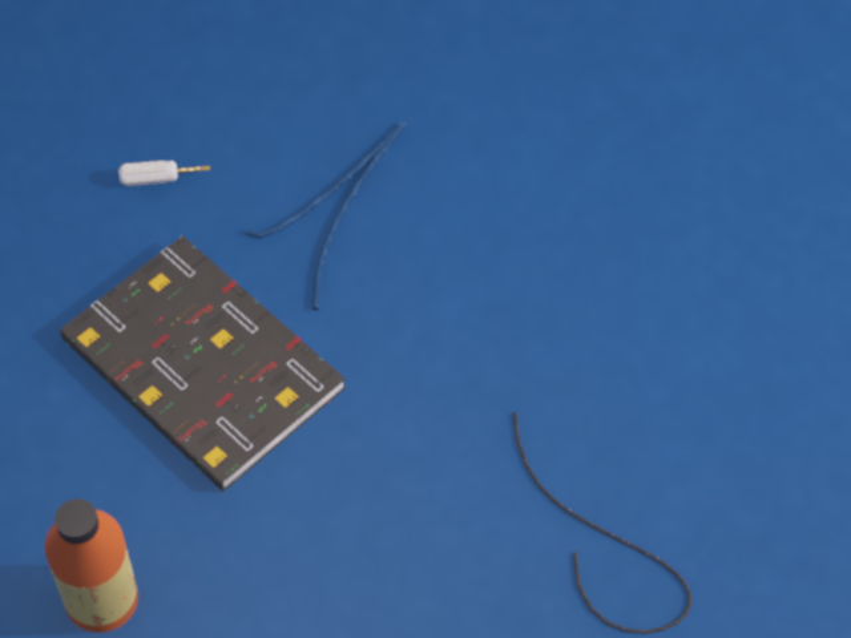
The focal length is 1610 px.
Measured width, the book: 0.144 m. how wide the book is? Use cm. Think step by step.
Actual span = 14.4 cm (from the question)
There's nothing to calculate: the width is 14.4 cm.
